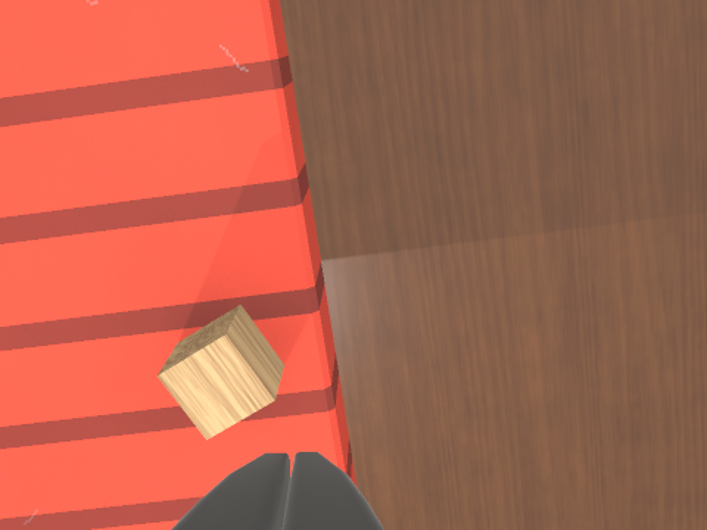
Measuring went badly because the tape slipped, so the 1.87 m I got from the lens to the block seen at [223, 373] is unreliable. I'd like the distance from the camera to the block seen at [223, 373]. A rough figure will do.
0.21 m.

